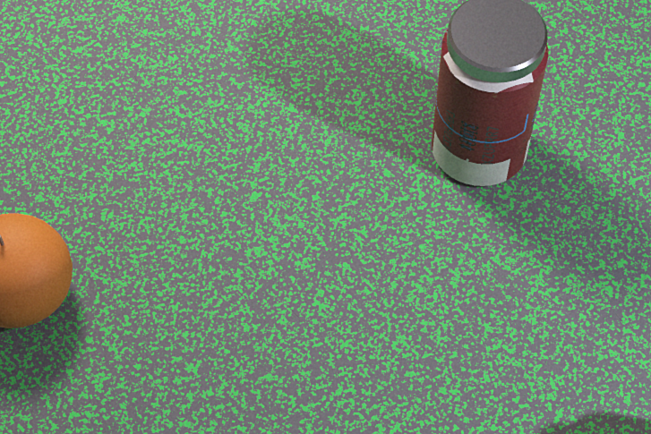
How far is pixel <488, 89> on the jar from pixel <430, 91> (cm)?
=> 15.2
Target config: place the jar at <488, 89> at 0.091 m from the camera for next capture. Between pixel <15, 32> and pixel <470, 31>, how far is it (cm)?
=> 38.2
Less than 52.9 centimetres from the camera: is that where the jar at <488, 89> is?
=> no
